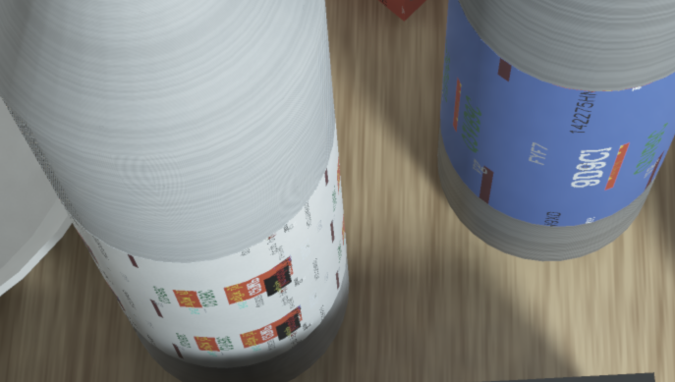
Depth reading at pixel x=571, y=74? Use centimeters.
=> 42.7 cm
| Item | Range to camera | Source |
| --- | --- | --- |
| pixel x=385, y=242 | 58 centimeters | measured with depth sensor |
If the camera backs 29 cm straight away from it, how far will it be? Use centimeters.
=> 87 cm
